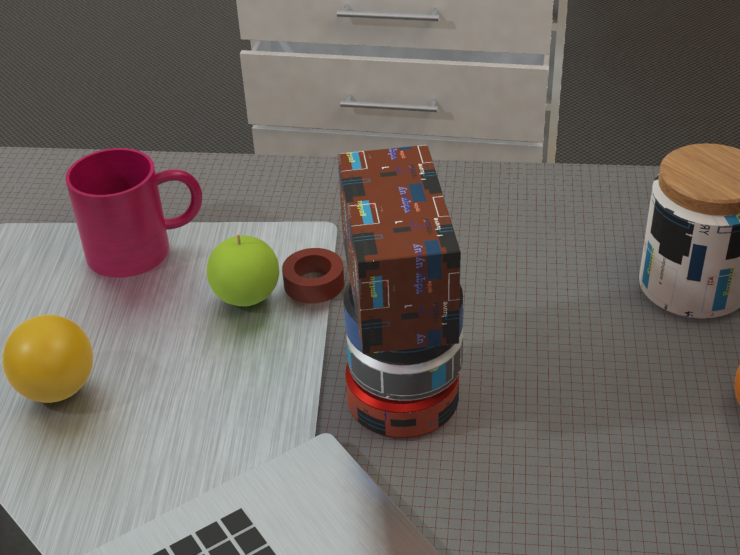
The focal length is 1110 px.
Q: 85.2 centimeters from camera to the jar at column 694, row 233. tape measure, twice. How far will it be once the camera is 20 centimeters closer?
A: 65.2 centimeters
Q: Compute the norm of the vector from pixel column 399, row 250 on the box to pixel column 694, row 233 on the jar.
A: 28 centimeters
